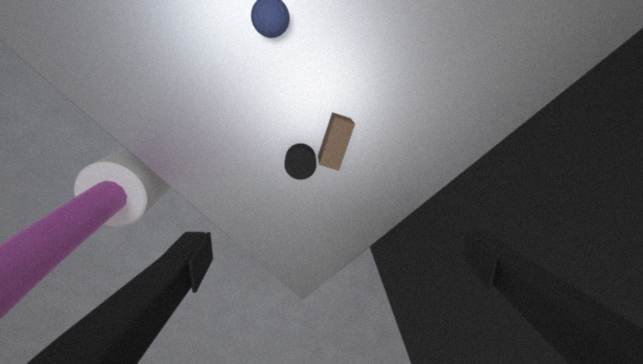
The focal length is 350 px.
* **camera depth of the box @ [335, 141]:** 41 centimetres
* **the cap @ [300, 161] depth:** 43 centimetres
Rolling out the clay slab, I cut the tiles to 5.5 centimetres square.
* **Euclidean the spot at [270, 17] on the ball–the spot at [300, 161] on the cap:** 16 centimetres
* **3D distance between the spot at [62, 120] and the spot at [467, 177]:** 128 centimetres
